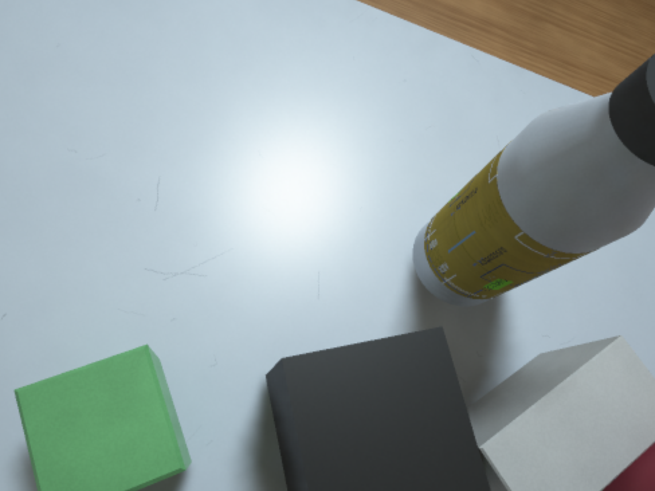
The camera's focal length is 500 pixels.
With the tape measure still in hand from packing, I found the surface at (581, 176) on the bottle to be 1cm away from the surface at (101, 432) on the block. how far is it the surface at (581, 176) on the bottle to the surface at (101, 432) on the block I think there's been a mix-up: it looks like 17cm, not 1cm.
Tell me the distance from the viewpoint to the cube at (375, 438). I'd say 16.3cm.
